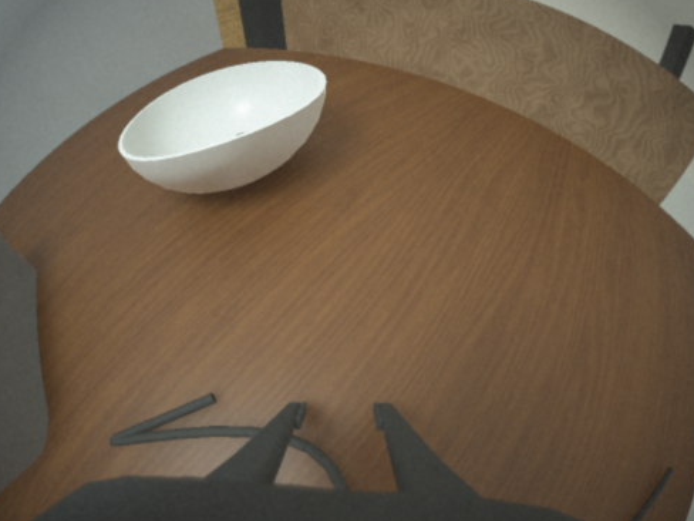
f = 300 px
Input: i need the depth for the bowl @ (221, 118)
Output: Around 26.8 cm.
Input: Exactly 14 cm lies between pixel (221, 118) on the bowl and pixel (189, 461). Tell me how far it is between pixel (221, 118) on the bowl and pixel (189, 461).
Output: I get 14 cm.
